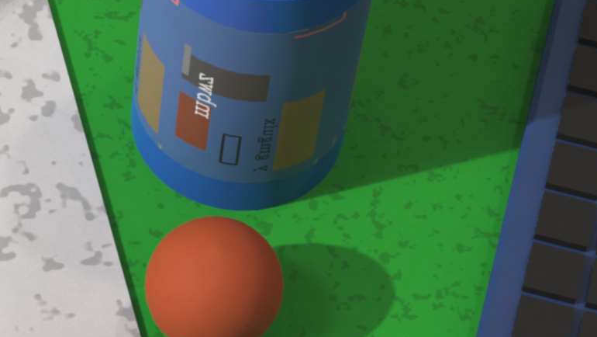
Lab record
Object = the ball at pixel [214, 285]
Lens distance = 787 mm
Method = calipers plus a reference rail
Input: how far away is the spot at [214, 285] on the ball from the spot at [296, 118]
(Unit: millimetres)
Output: 58
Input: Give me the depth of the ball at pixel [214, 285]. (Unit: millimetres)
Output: 787
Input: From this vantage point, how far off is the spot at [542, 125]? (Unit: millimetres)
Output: 859
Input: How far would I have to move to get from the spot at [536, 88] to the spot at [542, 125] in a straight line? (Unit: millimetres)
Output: 15
